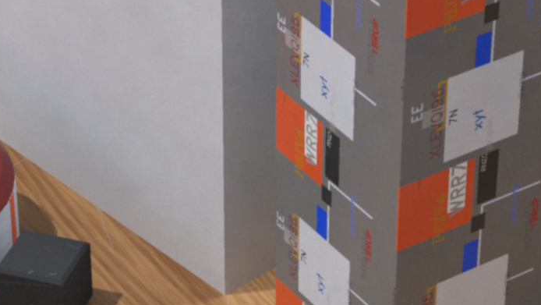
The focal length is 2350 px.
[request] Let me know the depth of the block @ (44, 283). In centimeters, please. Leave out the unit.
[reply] 77.2
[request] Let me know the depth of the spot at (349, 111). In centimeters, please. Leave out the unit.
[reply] 68.6
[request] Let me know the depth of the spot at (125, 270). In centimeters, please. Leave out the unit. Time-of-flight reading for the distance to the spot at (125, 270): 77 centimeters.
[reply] 77
